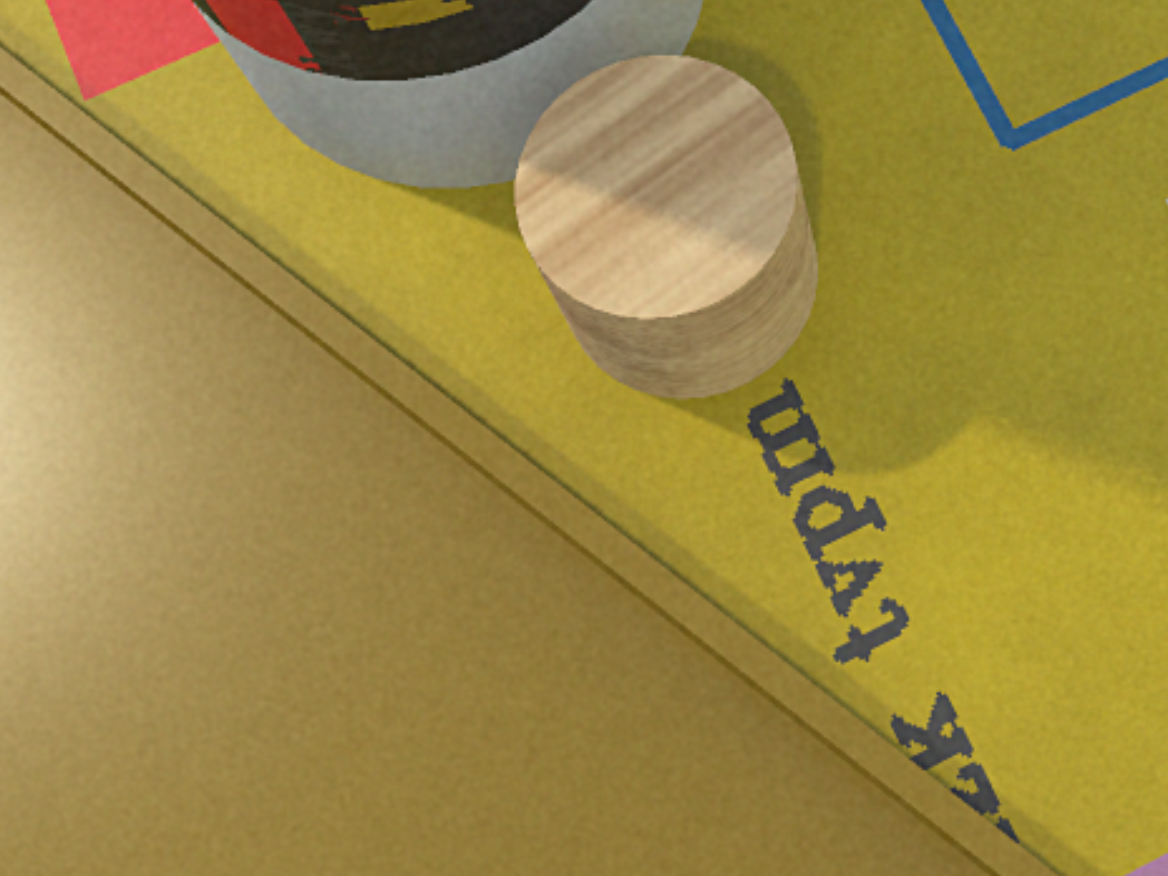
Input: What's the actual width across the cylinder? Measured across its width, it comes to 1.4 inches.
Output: 1.4 inches
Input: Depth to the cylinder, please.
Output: 12.6 inches
